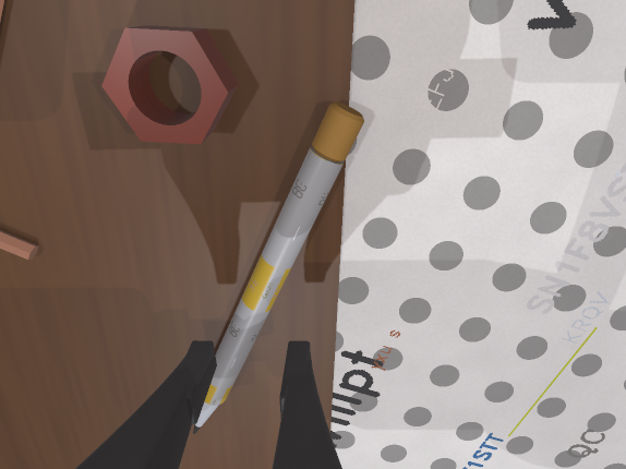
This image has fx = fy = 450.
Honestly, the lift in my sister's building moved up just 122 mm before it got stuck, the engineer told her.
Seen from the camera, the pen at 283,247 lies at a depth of 129 mm.
